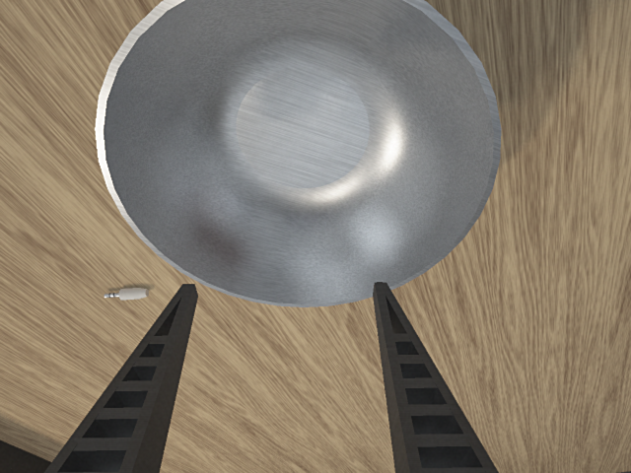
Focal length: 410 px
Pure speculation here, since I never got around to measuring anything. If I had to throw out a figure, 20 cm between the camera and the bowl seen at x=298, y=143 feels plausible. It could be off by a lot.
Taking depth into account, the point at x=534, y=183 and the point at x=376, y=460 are 48 cm apart.
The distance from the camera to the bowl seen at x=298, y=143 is 23 cm.
